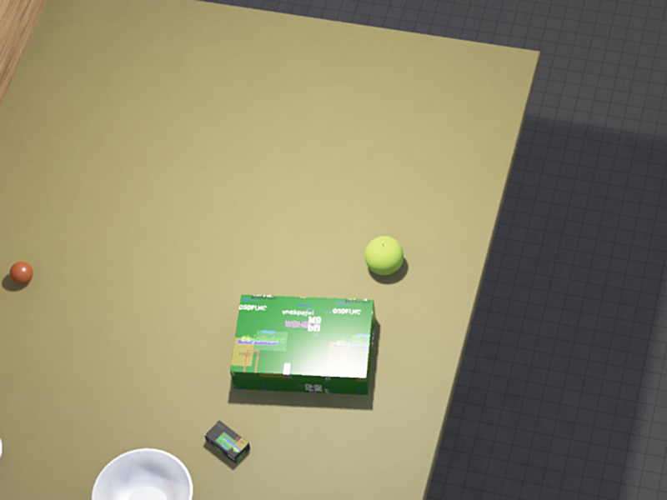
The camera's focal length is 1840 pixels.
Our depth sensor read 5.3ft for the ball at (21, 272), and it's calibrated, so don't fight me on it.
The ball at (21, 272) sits 5.3ft from the camera.
